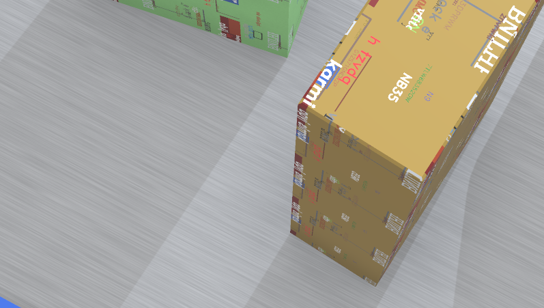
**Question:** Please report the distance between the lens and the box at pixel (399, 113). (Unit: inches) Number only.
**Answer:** 14.5

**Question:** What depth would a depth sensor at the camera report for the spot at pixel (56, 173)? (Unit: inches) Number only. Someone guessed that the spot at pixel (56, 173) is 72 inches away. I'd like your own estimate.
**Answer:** 21.4

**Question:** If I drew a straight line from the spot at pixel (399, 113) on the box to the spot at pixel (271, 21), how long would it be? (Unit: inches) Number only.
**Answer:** 6.3

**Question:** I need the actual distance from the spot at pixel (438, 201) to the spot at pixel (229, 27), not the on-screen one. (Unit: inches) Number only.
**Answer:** 4.2

